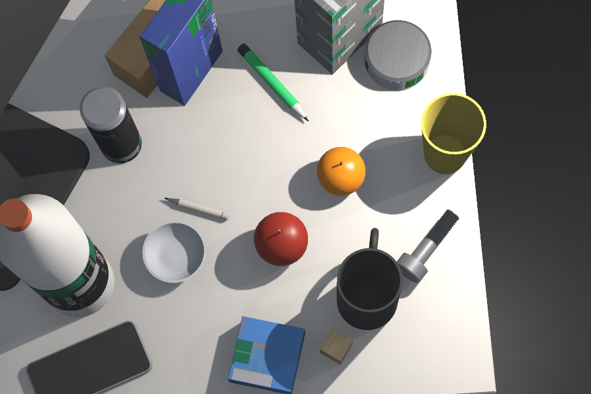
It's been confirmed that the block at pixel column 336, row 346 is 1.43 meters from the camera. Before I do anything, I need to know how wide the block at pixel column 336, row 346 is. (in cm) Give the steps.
Depth ~ 143.0 cm (your figure)
Opposite edges: (325, 340), (346, 353)
Apparent size = sqrt((346 - 325)**2 + (353 - 340)**2) = 25 px
Focal length ~ 1180 px
True size = depth * apparent size / focal length = 143.0 * 25 / 1180 = 3.0 cm
